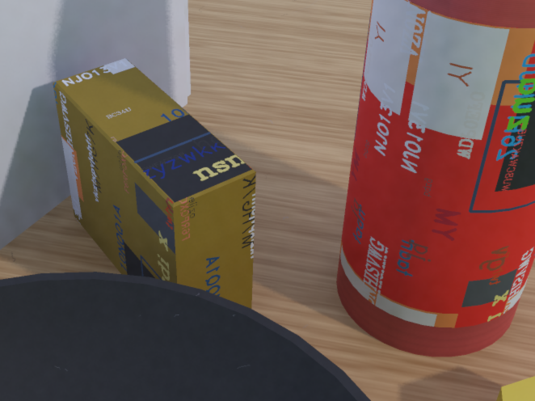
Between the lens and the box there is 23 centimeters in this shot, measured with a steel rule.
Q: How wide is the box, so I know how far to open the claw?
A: 8.8 centimeters
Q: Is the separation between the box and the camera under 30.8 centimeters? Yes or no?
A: Yes.
